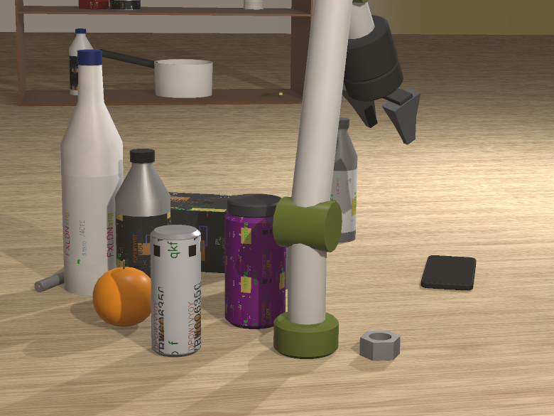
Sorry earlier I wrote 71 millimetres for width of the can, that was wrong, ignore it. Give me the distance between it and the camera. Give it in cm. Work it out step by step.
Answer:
Actual span ≈ 5.2 cm
Edges: (150, 290), (200, 290)
Span in pixels = 200 - 150 = 50 px
Focal length ≈ 1140 px
Distance = focal length · actual span / span in pixels = 1140 · 5.2 / 50 = 118.6 cm
